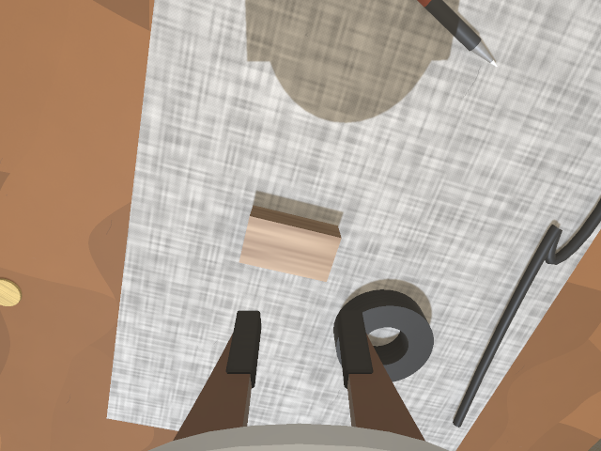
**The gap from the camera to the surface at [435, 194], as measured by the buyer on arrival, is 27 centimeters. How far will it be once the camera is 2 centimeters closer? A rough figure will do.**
25 centimeters

